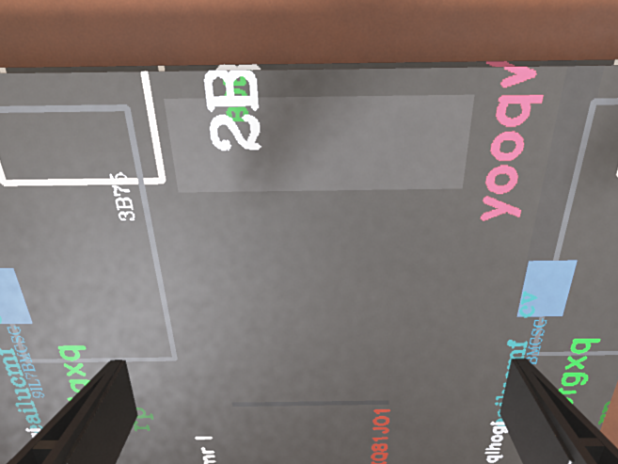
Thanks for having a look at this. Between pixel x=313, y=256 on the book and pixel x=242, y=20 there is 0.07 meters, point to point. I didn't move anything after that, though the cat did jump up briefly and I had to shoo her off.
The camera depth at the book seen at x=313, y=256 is 0.138 meters.
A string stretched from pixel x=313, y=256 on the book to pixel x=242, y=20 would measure 0.07 meters.
